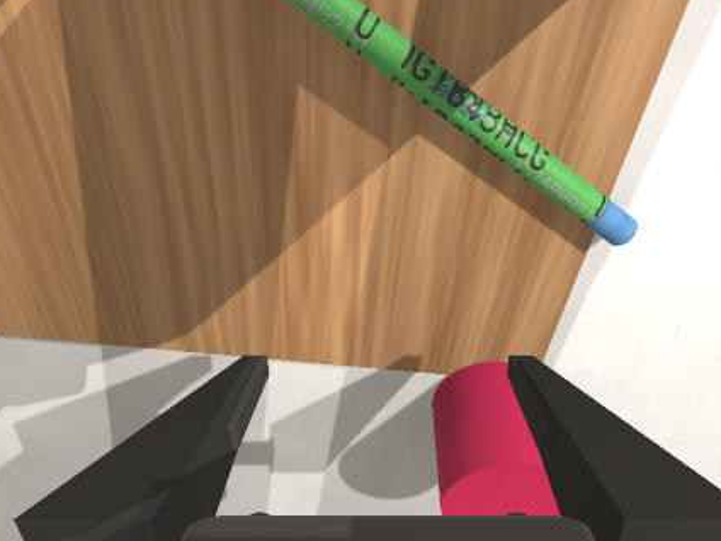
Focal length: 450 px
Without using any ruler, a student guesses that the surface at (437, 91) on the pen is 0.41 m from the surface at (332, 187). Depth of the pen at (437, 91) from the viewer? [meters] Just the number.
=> 0.108
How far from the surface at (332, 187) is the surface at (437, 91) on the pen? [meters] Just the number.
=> 0.041
